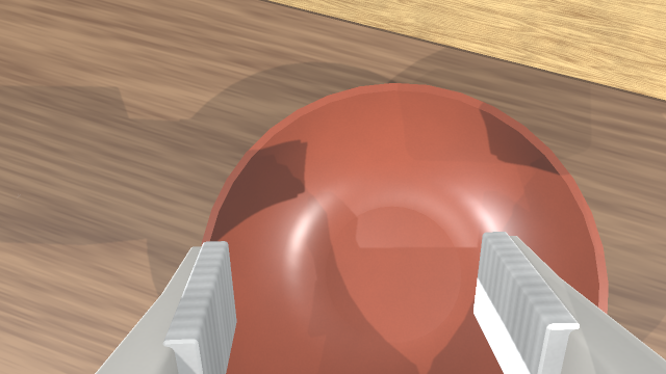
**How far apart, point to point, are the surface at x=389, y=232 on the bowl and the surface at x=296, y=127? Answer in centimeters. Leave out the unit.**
6

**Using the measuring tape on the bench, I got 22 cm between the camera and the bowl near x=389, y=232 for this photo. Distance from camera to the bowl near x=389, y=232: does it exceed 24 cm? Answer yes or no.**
No.

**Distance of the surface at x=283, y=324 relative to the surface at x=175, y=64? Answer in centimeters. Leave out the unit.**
14

